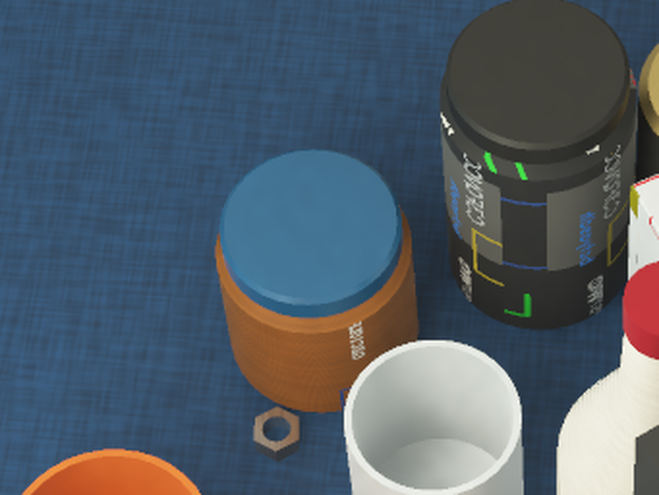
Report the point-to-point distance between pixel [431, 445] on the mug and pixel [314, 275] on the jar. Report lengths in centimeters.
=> 10.8 centimetres
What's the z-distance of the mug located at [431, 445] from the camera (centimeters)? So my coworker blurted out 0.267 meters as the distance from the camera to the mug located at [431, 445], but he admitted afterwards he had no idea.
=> 142.2 centimetres
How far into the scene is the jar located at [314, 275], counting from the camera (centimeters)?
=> 136.3 centimetres
